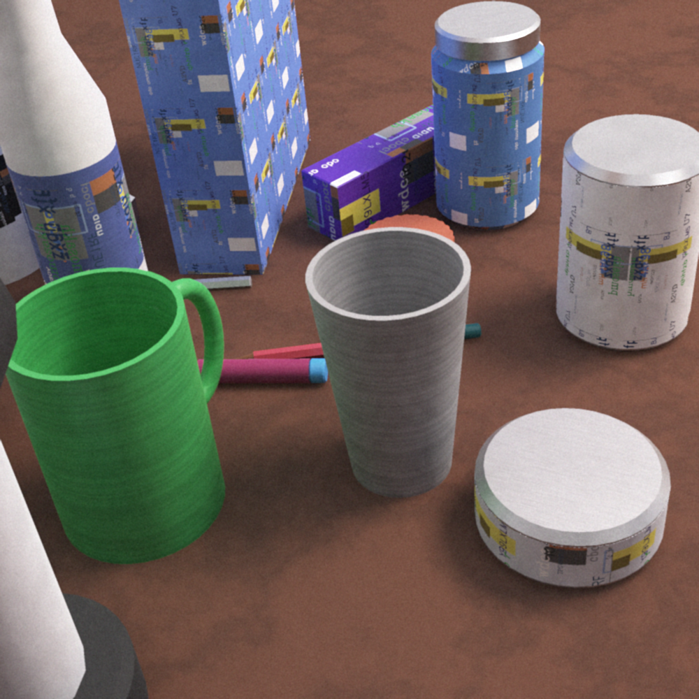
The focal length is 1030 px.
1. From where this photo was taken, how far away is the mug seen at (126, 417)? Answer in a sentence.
The range from the camera to the mug seen at (126, 417) is 42.8 cm.
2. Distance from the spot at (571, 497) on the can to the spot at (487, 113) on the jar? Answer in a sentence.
In the real scene, the spot at (487, 113) on the jar and the spot at (571, 497) on the can are separated by 27.4 cm, point to point.
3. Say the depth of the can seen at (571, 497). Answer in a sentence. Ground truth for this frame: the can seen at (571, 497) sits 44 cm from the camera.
The scene depth at the can seen at (571, 497) is 44 cm.
